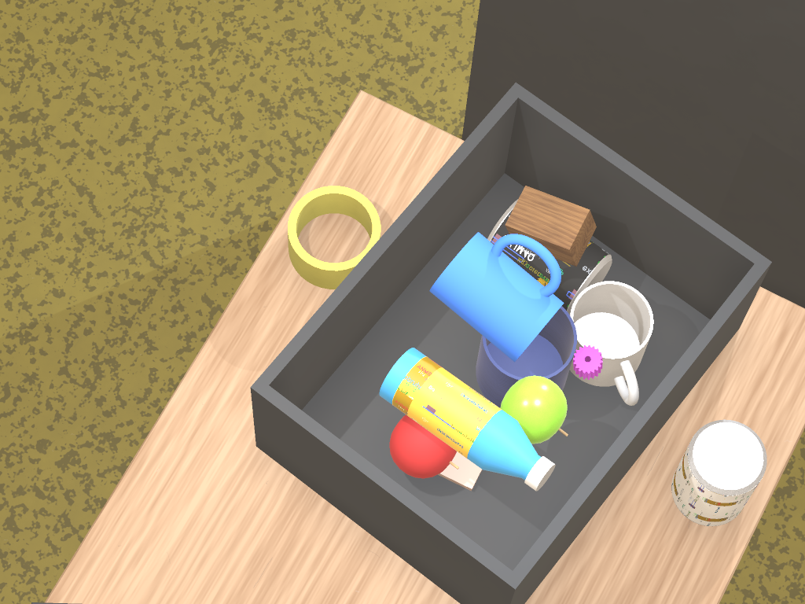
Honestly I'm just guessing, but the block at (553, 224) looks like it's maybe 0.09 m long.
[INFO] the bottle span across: 0.05 m
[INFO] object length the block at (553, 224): 0.08 m
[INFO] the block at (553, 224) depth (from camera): 2.04 m
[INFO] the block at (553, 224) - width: 0.05 m
